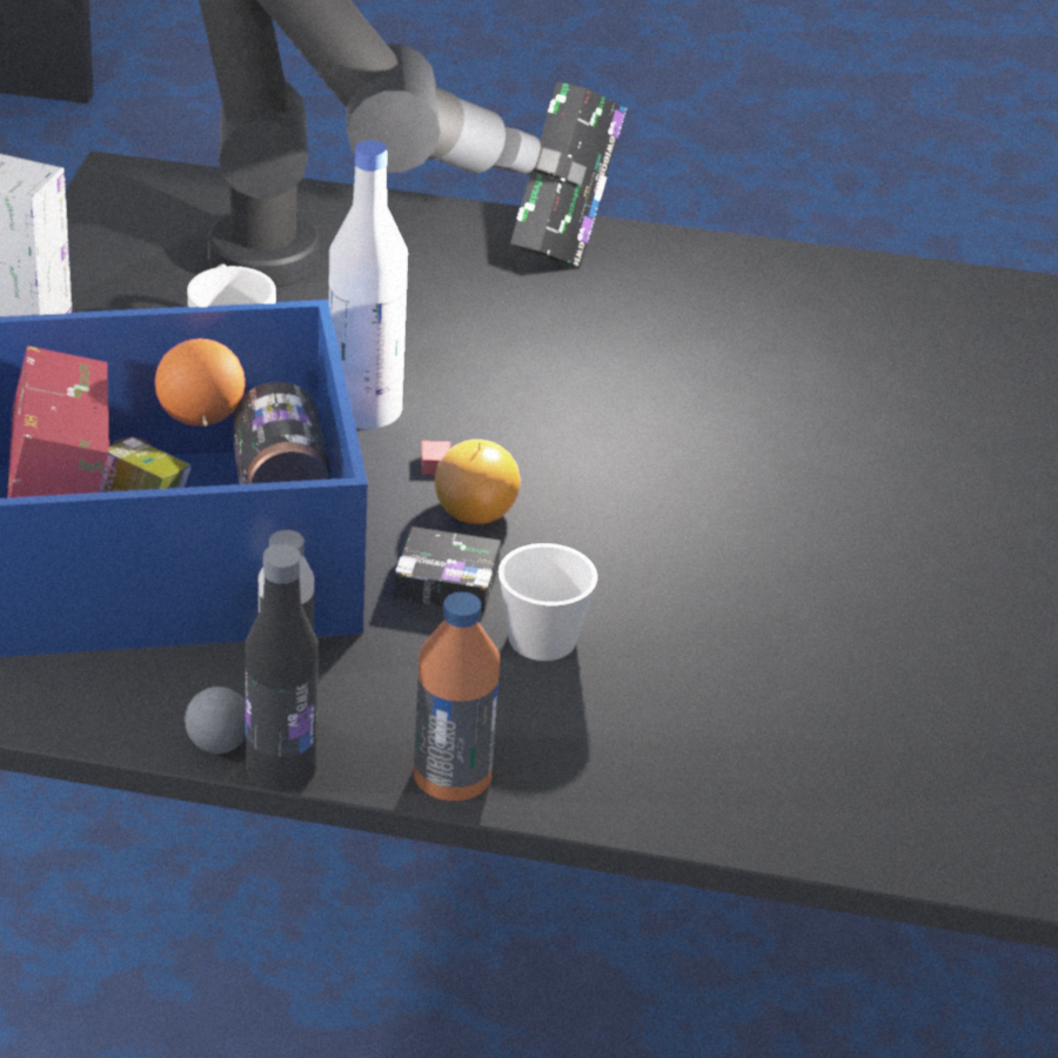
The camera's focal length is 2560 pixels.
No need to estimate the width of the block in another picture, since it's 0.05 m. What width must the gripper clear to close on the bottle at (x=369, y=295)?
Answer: 0.07 m
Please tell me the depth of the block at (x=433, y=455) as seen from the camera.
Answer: 2.53 m
